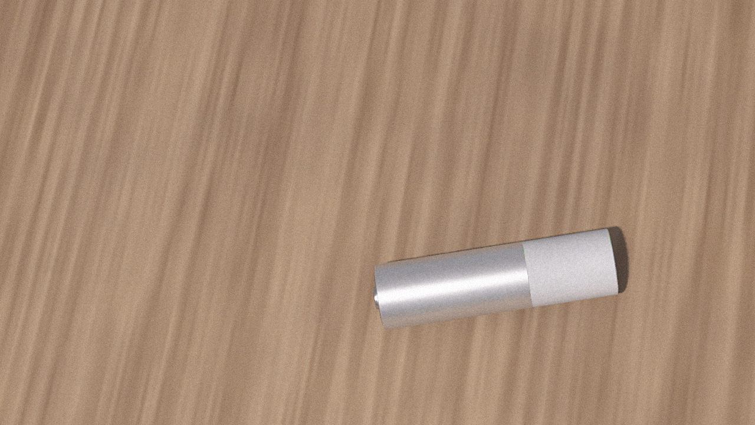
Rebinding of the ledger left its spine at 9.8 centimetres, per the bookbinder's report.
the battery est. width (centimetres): 1.8
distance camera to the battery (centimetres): 47.2
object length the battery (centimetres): 6.6
